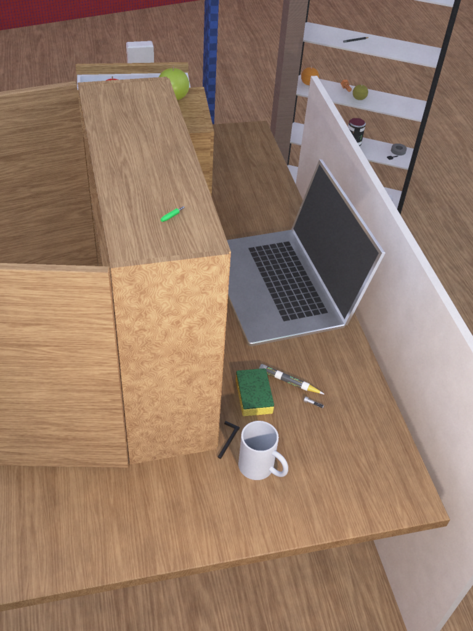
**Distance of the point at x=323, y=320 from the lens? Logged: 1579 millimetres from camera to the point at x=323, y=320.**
1579 millimetres

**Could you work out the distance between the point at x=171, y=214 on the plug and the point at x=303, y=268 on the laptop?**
710 millimetres

